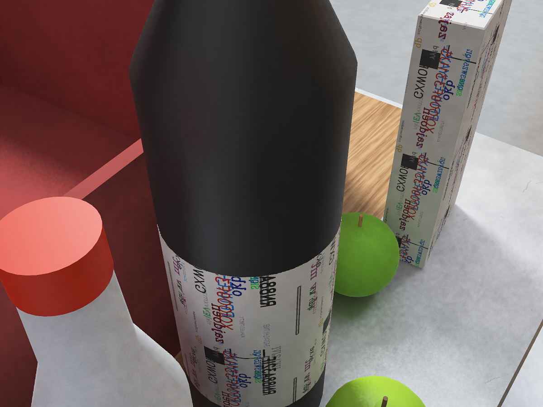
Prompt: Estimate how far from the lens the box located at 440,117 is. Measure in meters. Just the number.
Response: 0.365

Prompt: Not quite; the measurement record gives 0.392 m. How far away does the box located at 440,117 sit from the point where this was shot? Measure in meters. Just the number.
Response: 0.392

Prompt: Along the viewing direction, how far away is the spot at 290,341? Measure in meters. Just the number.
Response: 0.305

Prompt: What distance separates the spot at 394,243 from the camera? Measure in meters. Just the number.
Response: 0.439

